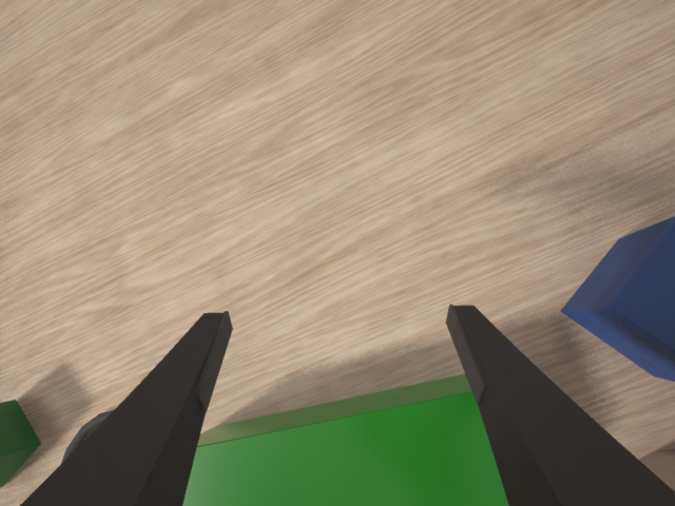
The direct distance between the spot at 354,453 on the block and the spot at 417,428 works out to 3 cm.
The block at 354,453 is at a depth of 15.4 cm.
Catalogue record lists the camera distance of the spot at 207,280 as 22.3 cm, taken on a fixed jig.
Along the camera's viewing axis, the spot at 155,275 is 23.2 cm out.
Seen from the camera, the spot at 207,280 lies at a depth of 22.3 cm.
